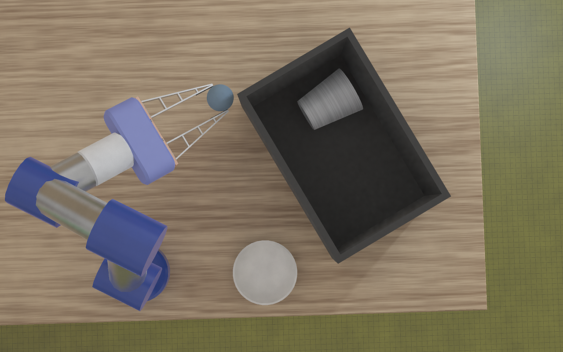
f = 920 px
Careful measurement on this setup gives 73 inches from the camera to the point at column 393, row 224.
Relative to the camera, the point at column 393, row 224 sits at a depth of 73 inches.
